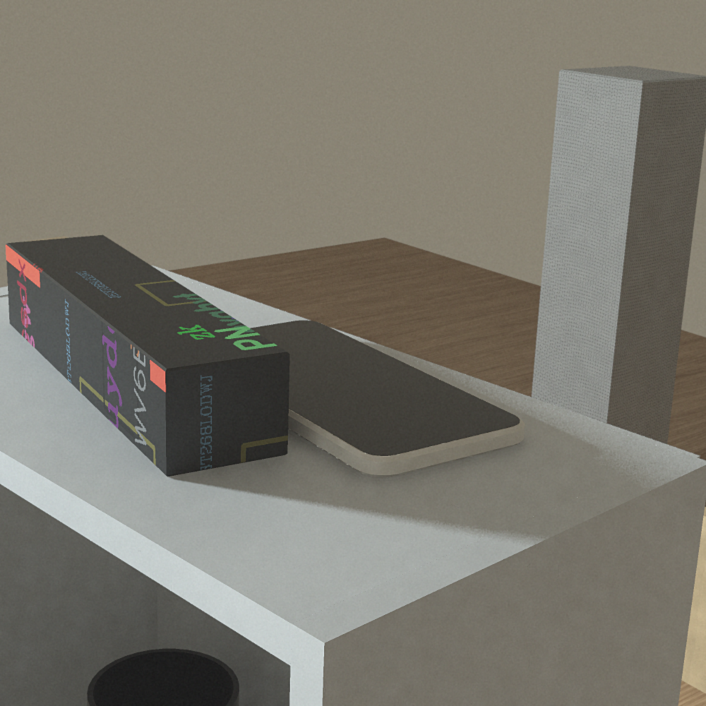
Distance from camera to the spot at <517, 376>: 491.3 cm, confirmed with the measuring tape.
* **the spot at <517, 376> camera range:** 491.3 cm
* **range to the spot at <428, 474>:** 46 cm
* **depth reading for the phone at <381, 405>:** 50.1 cm
